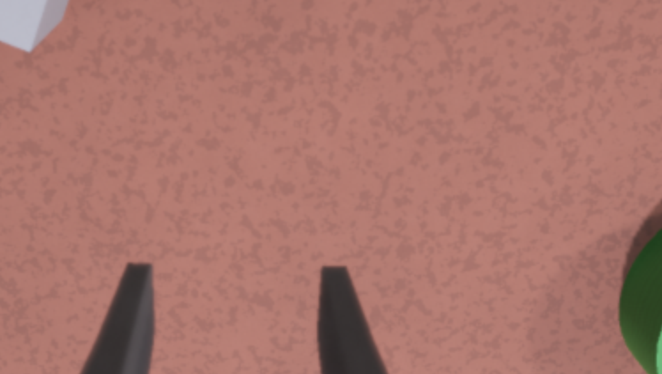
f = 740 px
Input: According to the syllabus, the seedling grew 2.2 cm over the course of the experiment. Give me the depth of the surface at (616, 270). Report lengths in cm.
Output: Depth: 20.4 cm.
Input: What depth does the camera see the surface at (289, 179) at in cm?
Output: I'd say 18.1 cm.
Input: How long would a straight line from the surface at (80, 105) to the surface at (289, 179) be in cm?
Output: Looks like 5.3 cm.
